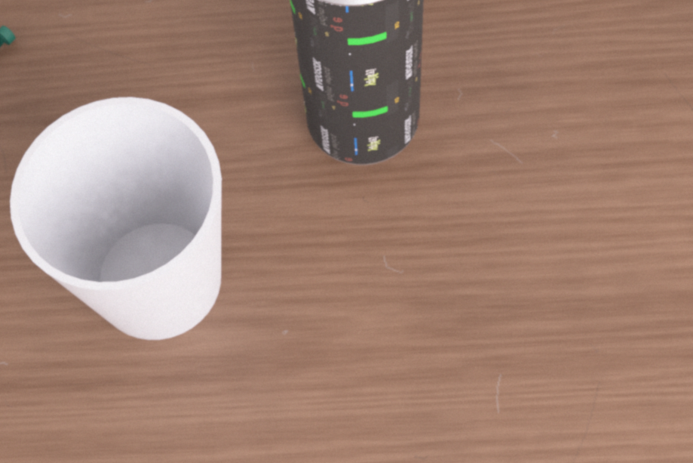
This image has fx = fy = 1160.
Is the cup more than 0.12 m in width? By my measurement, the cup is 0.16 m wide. Yes.
